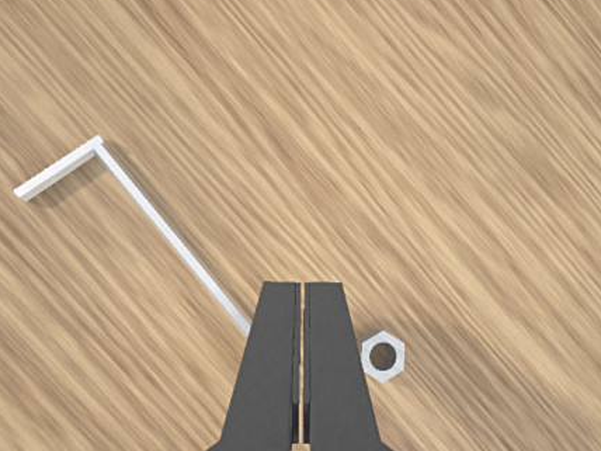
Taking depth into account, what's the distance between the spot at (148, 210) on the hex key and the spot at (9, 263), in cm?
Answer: Roughly 3.8 centimeters
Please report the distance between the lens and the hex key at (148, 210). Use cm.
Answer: Roughly 11.5 centimeters
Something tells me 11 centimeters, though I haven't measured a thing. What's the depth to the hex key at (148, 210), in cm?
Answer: Roughly 11.5 centimeters
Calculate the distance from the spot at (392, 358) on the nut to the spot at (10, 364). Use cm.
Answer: Roughly 10.4 centimeters
